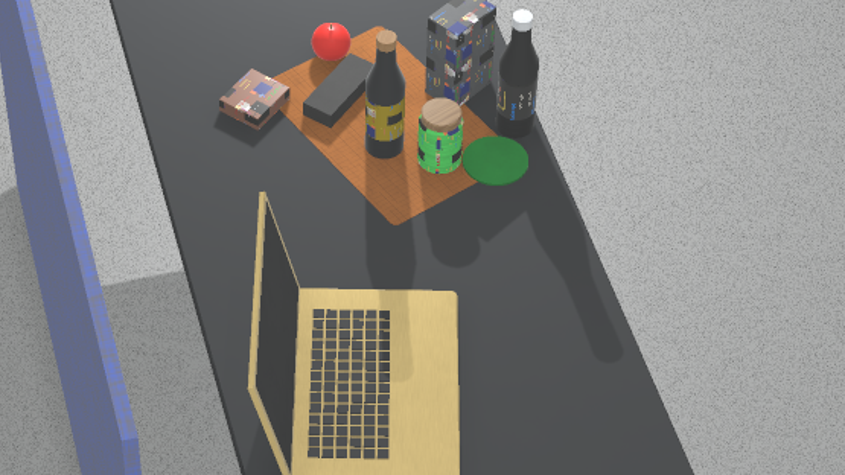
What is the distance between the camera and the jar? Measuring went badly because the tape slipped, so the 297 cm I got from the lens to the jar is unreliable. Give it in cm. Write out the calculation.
Real span ≈ 6.4 cm
Edge pixels: (419, 135), (462, 135)
Apparent span = 462 − 419 = 43 px
Focal length ≈ 2440 px
Depth = focal length × real span / apparent span = 2440 × 6.4 / 43 = 363.2 cm
